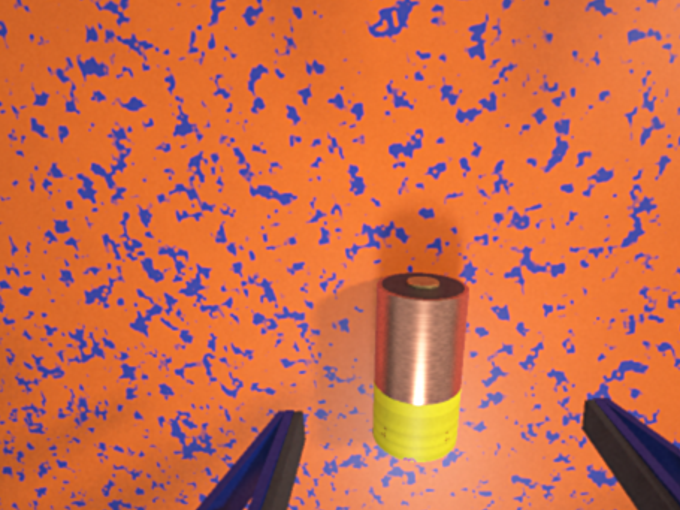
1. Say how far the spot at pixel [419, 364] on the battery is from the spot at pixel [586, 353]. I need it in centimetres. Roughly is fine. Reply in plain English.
Going straight from the spot at pixel [419, 364] on the battery to the spot at pixel [586, 353] covers 8 cm.
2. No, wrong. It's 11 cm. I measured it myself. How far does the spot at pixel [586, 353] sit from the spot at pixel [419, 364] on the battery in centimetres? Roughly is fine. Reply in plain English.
A straight line from the spot at pixel [419, 364] on the battery to the spot at pixel [586, 353] would be 11 cm long.
